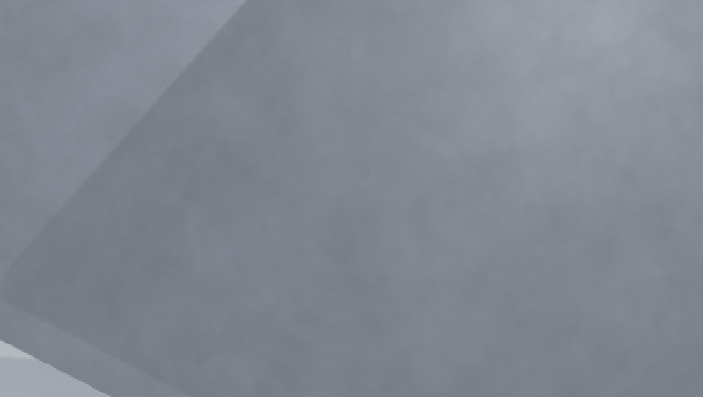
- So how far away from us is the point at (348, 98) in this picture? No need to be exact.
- 90 centimetres
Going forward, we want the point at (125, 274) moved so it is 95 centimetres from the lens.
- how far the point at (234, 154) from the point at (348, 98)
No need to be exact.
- 14 centimetres
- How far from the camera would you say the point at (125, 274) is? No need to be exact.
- 98 centimetres
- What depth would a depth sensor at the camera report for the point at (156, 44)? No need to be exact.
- 93 centimetres
